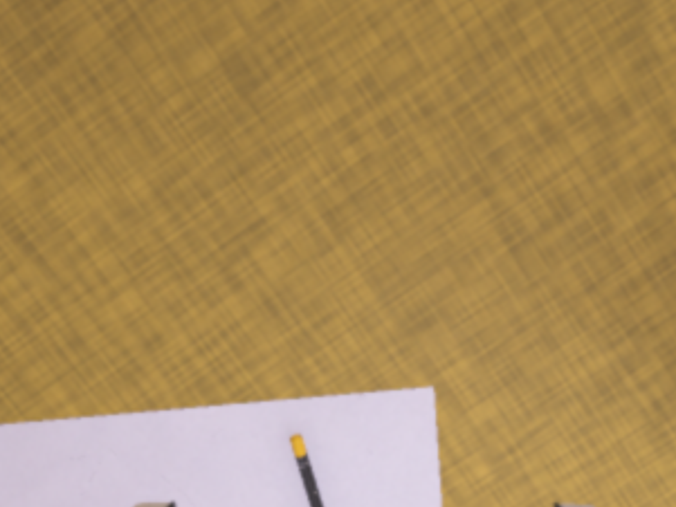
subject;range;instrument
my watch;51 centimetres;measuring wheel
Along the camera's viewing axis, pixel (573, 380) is 40.4 centimetres out.
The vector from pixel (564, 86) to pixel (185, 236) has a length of 23.5 centimetres.
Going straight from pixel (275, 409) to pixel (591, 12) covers 29.4 centimetres.
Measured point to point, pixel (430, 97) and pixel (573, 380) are 19.1 centimetres apart.
